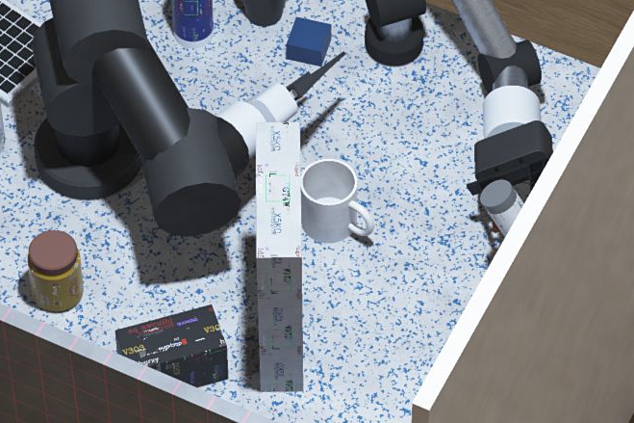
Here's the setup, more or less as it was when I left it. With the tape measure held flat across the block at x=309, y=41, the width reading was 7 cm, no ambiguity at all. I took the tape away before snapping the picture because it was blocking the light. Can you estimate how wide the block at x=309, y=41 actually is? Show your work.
Real span ~ 7.0 cm (from the question)
There's nothing to calculate: the width is 7.0 cm.
